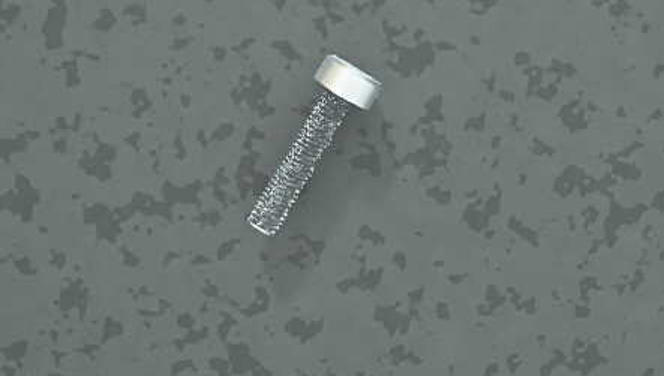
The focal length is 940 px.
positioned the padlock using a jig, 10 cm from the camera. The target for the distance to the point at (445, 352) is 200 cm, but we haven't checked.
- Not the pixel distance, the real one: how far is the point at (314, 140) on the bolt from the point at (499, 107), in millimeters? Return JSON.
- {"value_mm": 37}
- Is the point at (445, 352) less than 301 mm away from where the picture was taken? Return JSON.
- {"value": true}
